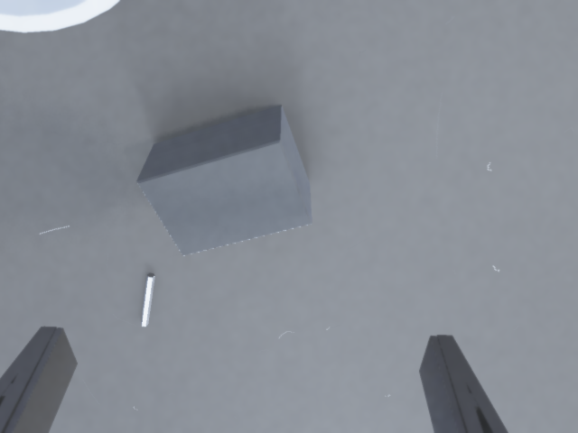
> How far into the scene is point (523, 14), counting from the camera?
The depth is 19.4cm.
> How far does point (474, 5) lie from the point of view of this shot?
19.2cm from the camera.
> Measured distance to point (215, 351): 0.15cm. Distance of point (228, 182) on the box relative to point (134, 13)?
7.9cm
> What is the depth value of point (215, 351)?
Roughly 33cm. The 0.15cm figure must have the wrong number or unit.
